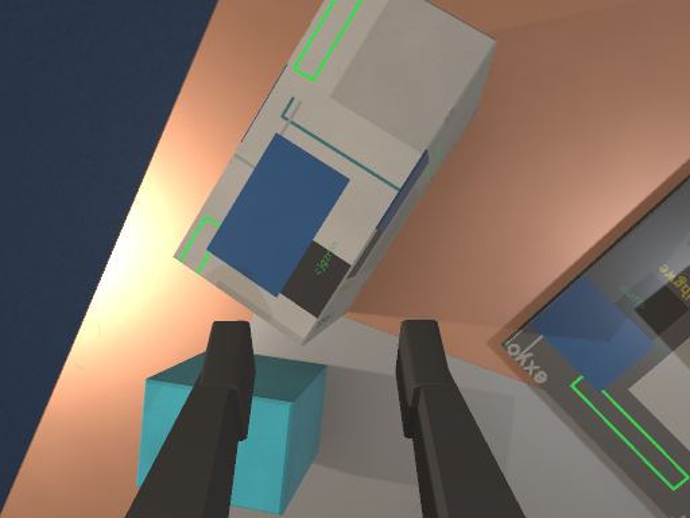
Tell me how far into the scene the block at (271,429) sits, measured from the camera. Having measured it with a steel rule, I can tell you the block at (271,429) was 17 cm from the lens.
That's 17 cm.
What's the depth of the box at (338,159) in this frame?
Depth: 14.4 cm.
